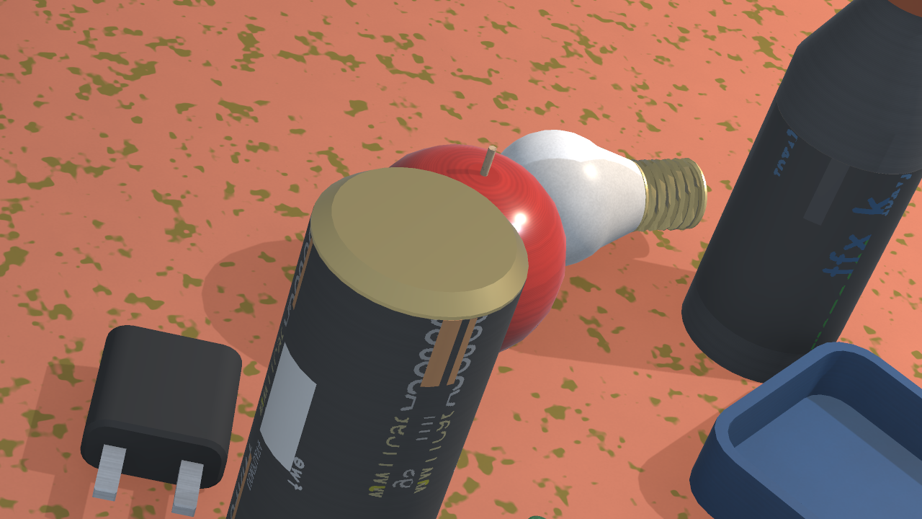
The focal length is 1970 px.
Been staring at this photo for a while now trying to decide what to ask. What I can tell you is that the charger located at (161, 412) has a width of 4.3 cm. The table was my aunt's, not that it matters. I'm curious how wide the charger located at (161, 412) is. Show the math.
Physical size = 4.3 cm (as stated)
Answer: 4.3 cm
